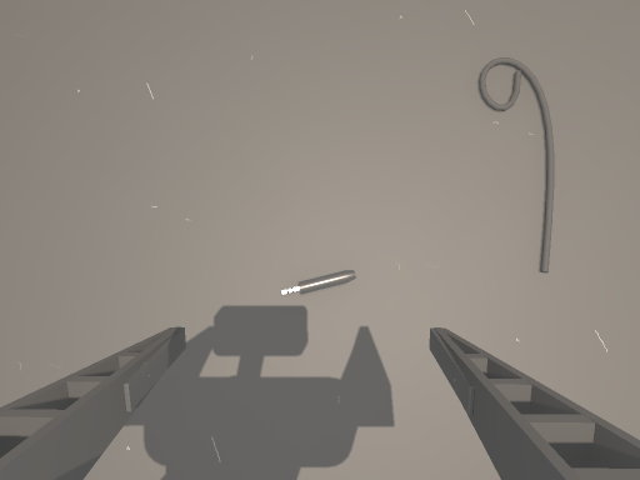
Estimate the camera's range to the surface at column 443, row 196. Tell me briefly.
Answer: About 27.8 centimetres from the camera.
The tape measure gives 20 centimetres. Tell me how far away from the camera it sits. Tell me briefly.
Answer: 20 centimetres, as you mentioned.
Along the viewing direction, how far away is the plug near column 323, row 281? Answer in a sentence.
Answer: It's 18.4 centimetres away.
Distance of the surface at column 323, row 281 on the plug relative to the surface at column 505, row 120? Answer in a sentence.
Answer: It comes to 14.4 centimetres.
